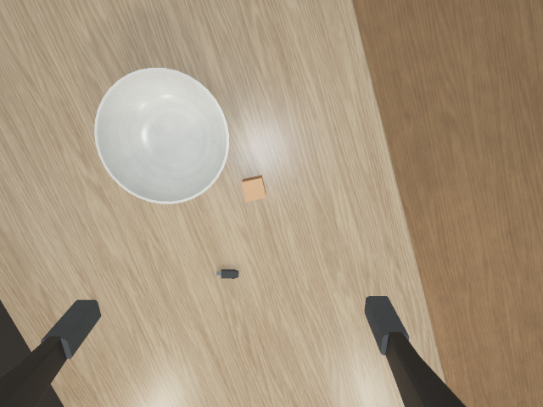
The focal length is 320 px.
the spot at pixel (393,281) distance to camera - 0.485 metres
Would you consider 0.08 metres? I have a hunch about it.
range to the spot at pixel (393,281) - 0.485 metres
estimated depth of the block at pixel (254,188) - 0.421 metres
